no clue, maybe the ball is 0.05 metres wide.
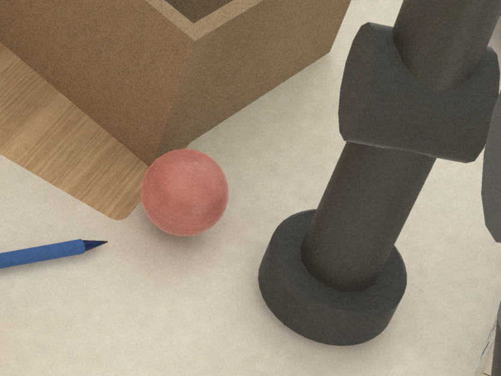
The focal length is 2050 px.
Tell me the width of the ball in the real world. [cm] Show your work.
Distance from the camera: about 131.6 cm
Edge pixels: (141, 192), (228, 192)
Apparent size = 228 - 141 = 87 px
Actual size = distance from the camera * apparent size / focal length = 131.6 * 87 / 2050 = 5.6 cm
